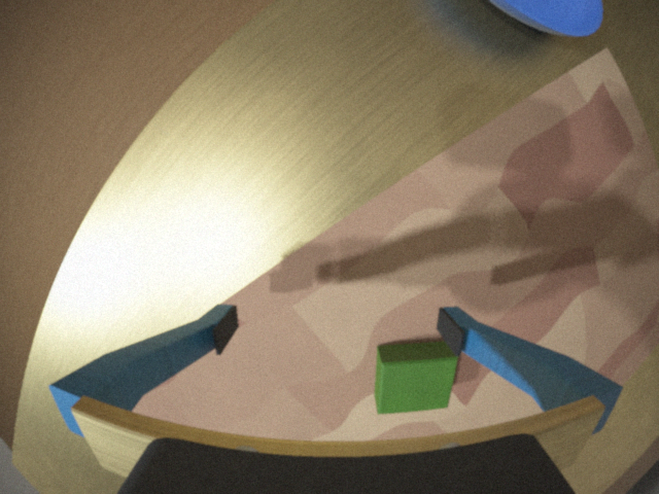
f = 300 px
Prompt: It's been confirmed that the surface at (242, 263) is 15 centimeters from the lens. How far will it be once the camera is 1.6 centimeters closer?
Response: 13.4 centimeters

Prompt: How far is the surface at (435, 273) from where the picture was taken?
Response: 14.8 centimeters

